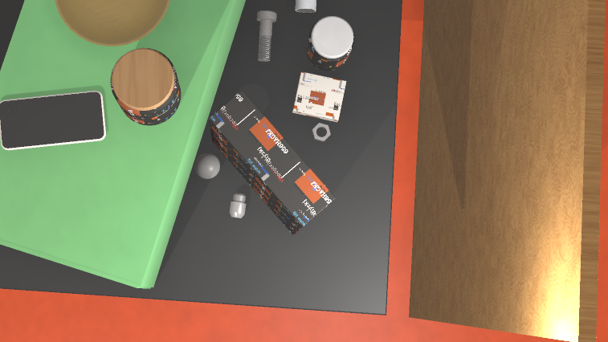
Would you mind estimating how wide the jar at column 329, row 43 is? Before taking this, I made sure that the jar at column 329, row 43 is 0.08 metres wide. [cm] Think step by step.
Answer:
Physical size ≈ 8.0 cm (given)
Answer: 8.0 cm
